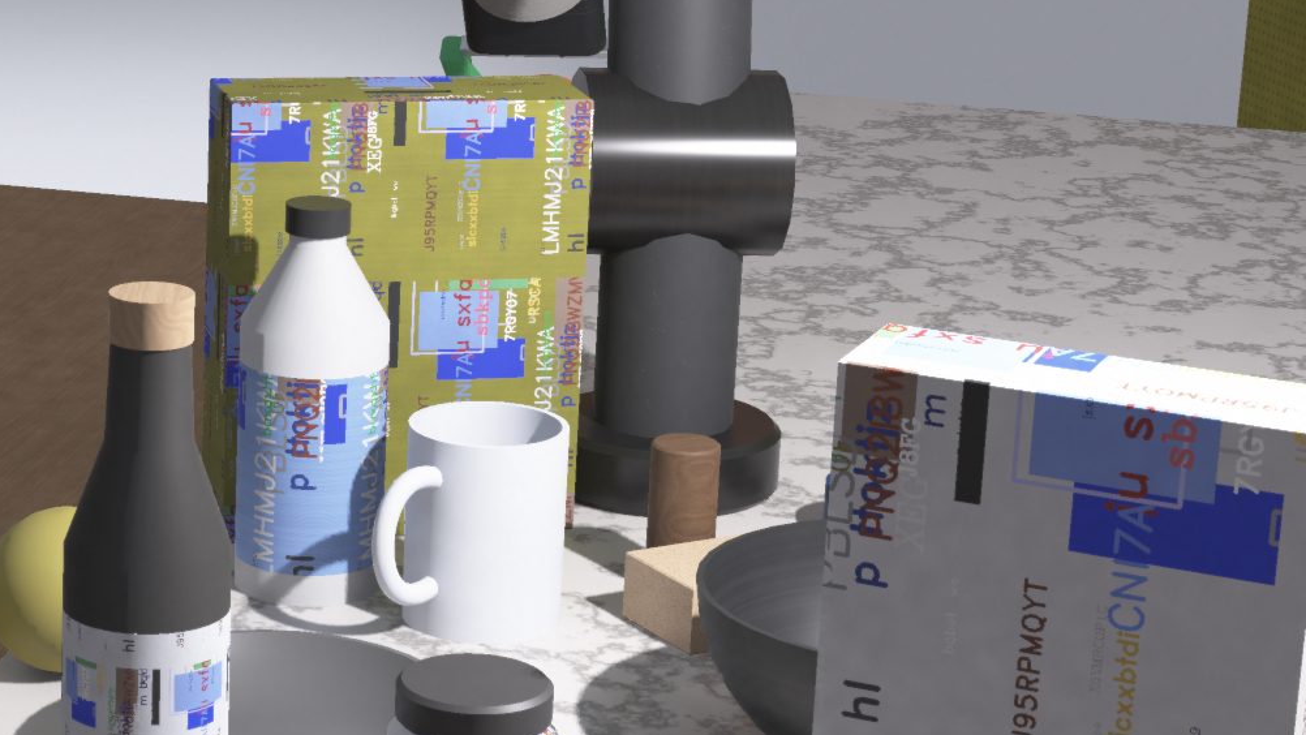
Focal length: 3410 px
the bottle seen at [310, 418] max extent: 0.188 m
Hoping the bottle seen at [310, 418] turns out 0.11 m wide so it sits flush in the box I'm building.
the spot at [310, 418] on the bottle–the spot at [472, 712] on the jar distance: 0.391 m
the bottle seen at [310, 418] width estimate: 0.067 m
